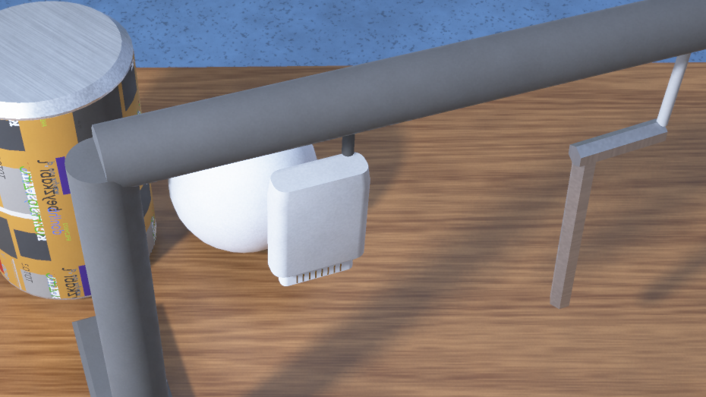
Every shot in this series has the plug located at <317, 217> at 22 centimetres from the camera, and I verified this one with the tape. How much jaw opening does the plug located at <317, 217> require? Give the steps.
Distance from the camera = 22.0 cm (from the question)
Endpoints: (267, 220), (366, 218)
Size in the image = sqrt((366 - 267)**2 + (220 - 218)**2) = 99 px
Focal length ~ 1030 px
Real size = distance from the camera * size in the image / focal length = 22.0 * 99 / 1030 = 2.1 cm
